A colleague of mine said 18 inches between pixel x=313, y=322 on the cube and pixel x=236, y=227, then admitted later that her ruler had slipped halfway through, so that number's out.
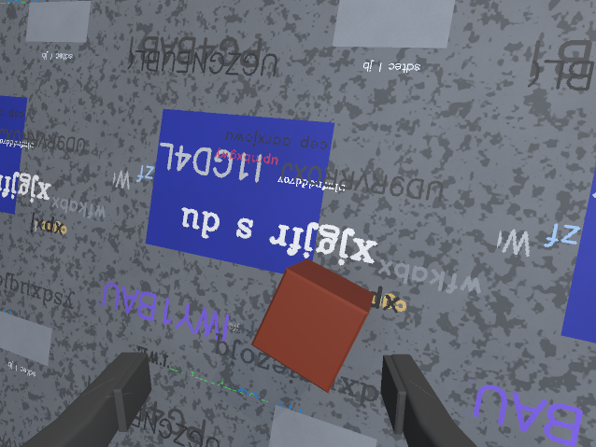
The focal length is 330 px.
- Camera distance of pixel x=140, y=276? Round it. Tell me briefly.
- 8 inches, roughly.
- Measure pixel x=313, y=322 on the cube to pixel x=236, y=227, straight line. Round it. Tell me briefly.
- 3 inches or so.
